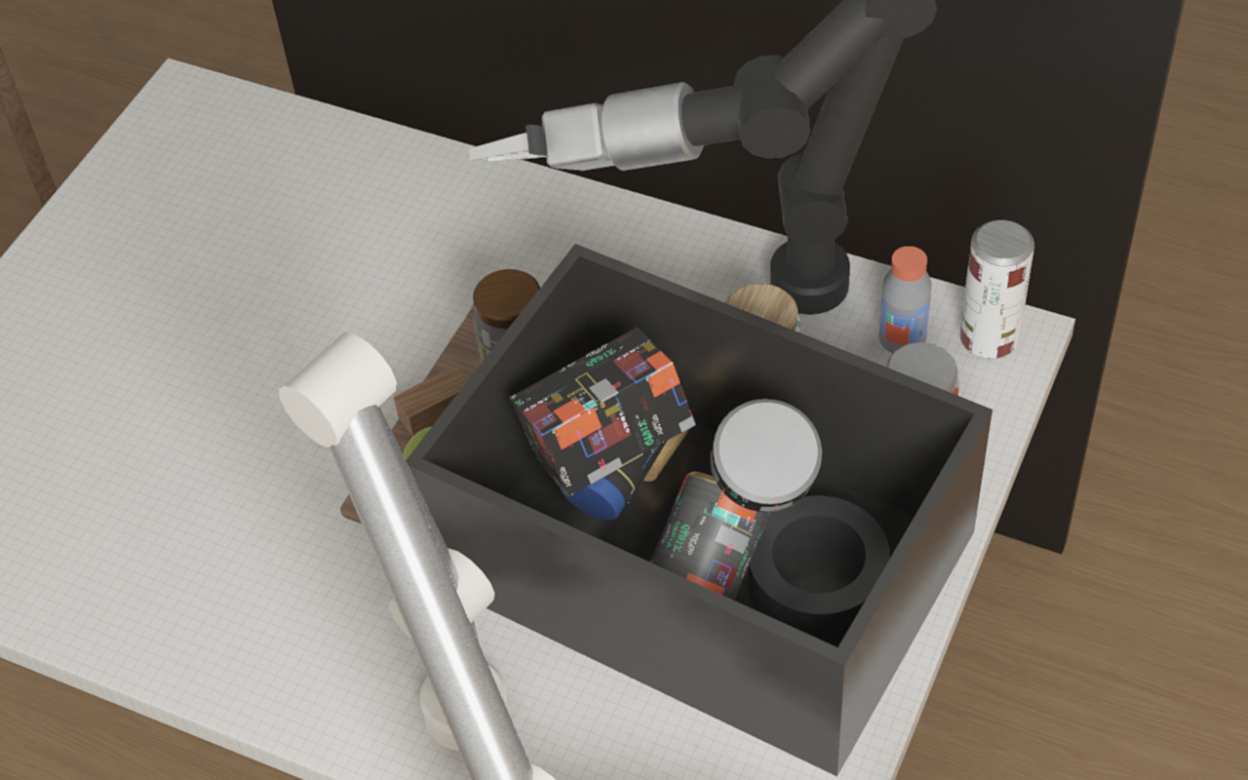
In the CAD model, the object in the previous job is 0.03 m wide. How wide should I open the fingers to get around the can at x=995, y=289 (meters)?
0.05 m
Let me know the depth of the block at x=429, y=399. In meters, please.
1.76 m
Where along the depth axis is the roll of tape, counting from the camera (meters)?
1.66 m
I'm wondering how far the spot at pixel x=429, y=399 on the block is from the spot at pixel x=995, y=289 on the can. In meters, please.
0.5 m
